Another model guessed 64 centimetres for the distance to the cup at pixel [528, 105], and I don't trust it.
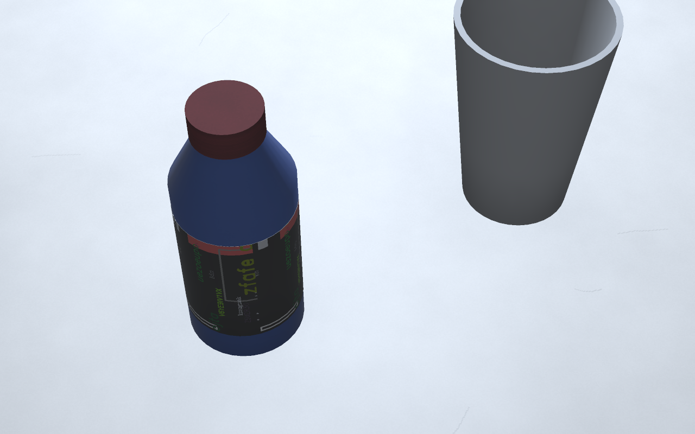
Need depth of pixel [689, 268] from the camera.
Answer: I'd say 56.2 centimetres.
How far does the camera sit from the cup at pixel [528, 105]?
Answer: 51 centimetres or so.
